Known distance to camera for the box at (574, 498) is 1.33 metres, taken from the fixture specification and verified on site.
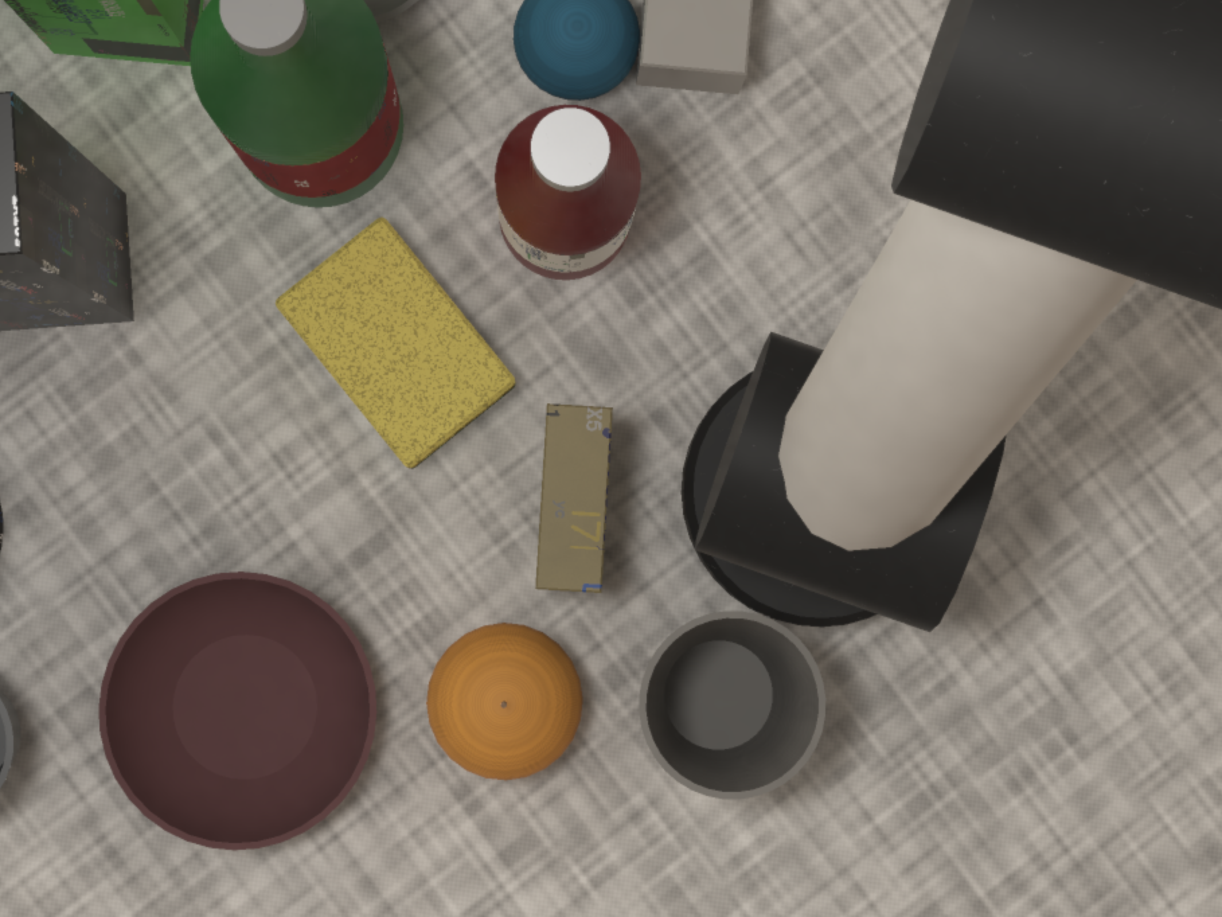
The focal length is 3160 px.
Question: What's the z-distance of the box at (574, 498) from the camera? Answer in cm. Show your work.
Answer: Depth = 133.0 cm, as given
No estimate is needed, so the answer is 133.0 cm.
